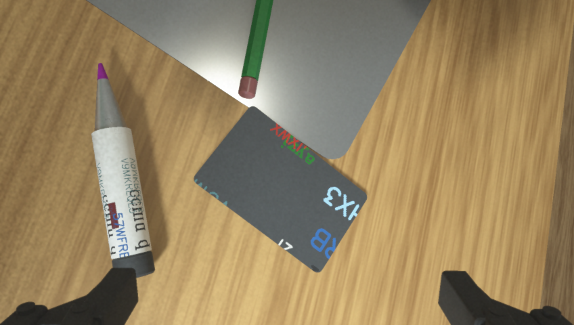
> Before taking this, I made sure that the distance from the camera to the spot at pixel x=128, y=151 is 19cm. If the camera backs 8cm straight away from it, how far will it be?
That comes to 27cm.
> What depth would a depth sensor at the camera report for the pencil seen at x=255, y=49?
The pencil seen at x=255, y=49 has a depth from the camera of 22cm.
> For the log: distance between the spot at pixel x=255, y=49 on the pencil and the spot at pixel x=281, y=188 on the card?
Between the spot at pixel x=255, y=49 on the pencil and the spot at pixel x=281, y=188 on the card, the distance is 8cm.
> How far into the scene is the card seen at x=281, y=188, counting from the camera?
The card seen at x=281, y=188 has a depth from the camera of 22cm.
